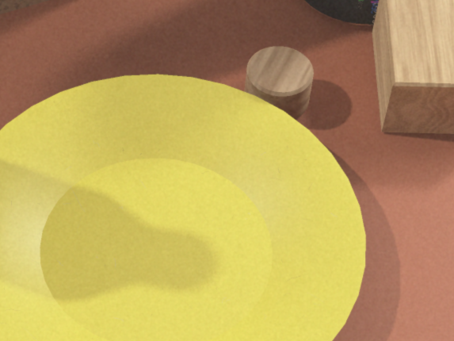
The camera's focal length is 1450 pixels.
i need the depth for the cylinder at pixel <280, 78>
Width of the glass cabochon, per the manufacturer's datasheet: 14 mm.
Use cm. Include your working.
True span ≈ 3.3 cm
Edge pixels: (249, 59), (310, 92)
Apparent span = √((310 − 249)² + (92 − 59)²) = 69 px
Depth = focal length × true span / apparent span = 1450 × 3.3 / 69 = 69.3 cm
